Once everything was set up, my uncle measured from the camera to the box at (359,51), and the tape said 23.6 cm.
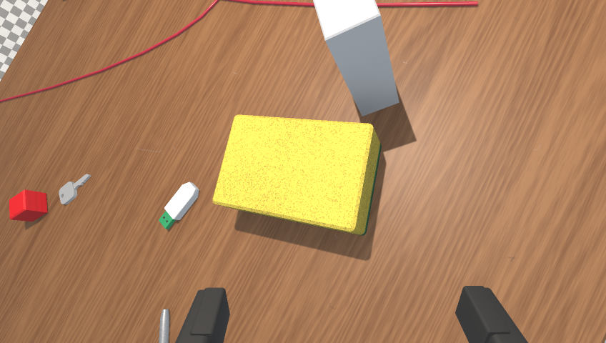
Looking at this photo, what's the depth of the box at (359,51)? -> It's 23.6 cm, as stated.
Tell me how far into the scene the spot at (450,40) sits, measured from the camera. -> It's 32.1 cm away.
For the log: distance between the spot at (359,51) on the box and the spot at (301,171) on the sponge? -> 10.8 cm
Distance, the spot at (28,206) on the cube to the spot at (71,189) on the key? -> 5.8 cm
